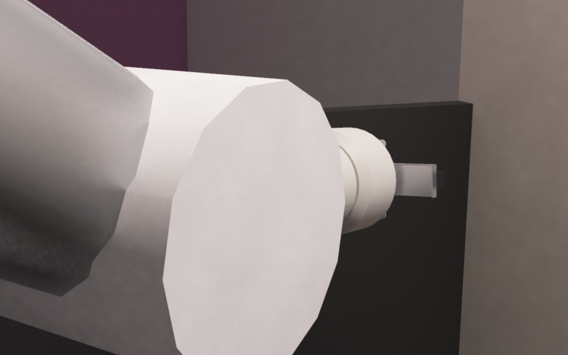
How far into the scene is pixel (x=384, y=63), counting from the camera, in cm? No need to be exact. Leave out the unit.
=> 340
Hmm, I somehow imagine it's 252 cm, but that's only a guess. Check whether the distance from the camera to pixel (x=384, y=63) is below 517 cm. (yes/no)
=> Yes.
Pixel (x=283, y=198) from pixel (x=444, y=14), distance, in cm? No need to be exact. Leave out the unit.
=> 300
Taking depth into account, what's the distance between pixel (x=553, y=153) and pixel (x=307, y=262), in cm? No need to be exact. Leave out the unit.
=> 33
